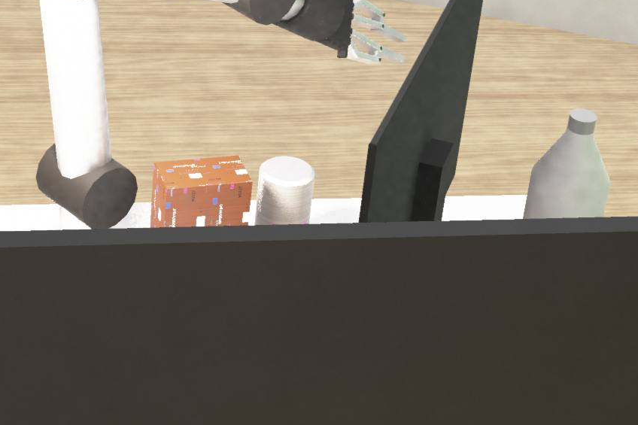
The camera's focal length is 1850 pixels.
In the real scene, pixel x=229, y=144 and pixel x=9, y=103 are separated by 0.5 m, point to point.
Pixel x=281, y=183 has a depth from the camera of 2.2 m.
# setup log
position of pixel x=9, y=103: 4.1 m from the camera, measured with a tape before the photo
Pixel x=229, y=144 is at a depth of 4 m.
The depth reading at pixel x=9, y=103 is 4.1 m.
